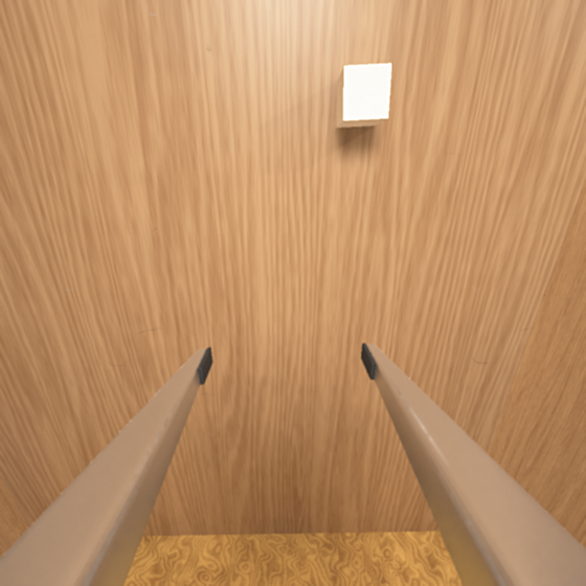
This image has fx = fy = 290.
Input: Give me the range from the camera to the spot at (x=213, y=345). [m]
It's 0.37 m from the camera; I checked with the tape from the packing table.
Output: 0.37 meters
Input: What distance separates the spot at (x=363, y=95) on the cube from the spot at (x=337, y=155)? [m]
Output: 0.059 meters
